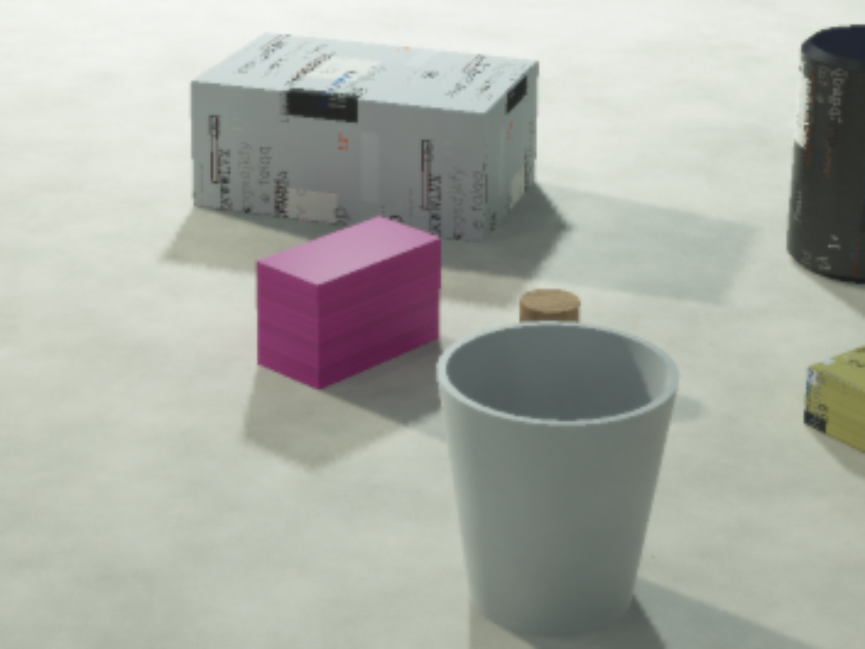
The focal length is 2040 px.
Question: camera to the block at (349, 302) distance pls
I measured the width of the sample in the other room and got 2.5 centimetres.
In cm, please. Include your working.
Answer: Actual size: about 6.0 cm
Edges: (325, 235), (373, 367)
Apparent size = sqrt((373 - 325)^2 + (367 - 235)^2) = 140 px
Distance = focal length * actual size / apparent size = 2040 * 6.0 / 140 = 87.4 cm
